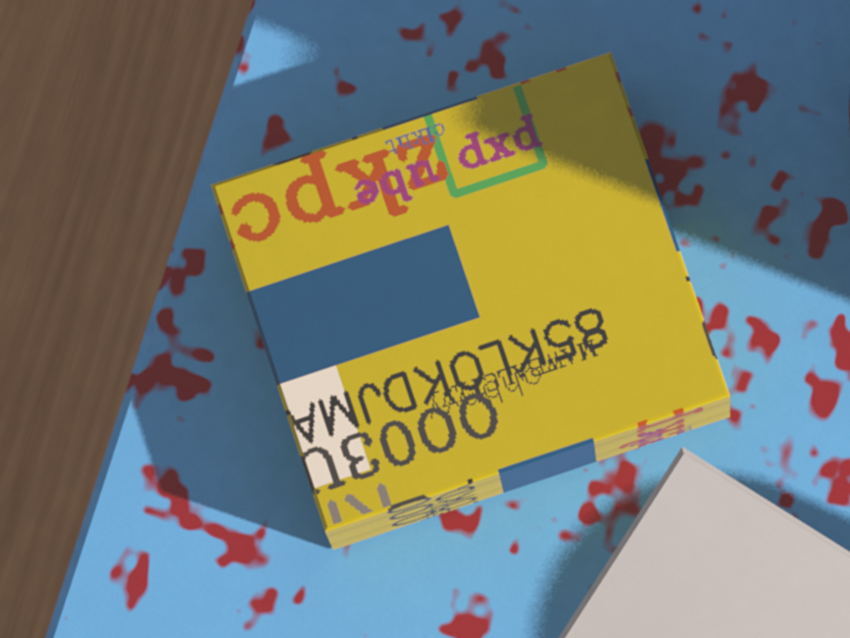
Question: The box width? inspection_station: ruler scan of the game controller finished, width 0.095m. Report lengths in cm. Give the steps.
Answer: Distance ~ 116.0 cm
Edges: (270, 367), (672, 233)
Apparent span = sqrt((672 - 270)**2 + (367 - 233)**2) = 424 px
Focal length ~ 5570 px
Physical span = distance * apparent span / focal length = 116.0 * 424 / 5570 = 8.8 cm
